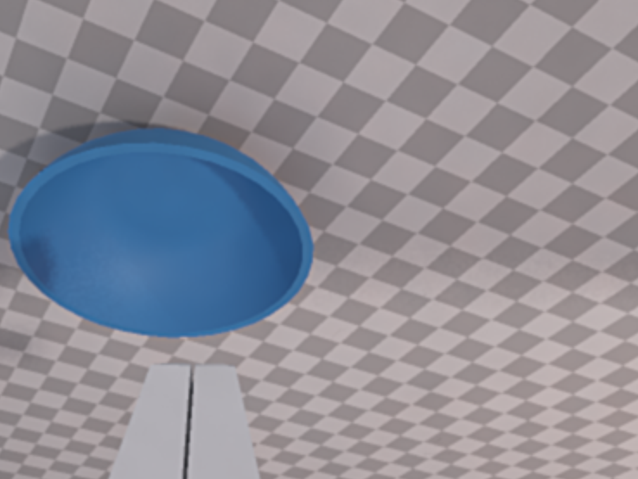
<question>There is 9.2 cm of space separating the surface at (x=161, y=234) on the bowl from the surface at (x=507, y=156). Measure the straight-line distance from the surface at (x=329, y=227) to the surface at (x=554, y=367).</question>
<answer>11 cm</answer>
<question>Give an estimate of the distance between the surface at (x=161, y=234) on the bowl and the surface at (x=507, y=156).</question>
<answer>No need to estimate: it's 9.2 cm.</answer>
